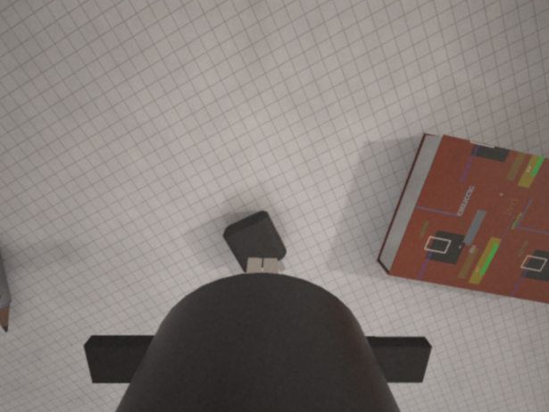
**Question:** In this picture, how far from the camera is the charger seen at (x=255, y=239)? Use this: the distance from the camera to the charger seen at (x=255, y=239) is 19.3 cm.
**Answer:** That's given as 19.3 cm.

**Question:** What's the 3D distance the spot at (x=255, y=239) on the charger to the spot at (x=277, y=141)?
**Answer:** Straight line: 7.3 cm.

